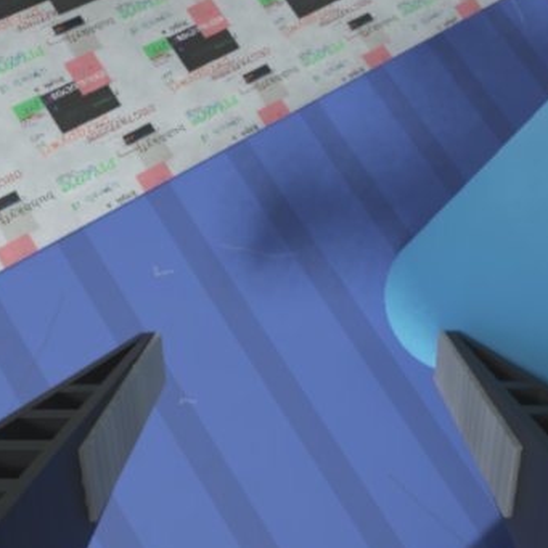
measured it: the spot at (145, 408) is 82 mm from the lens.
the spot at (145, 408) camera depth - 82 mm
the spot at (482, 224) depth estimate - 73 mm
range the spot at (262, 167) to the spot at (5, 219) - 966 mm
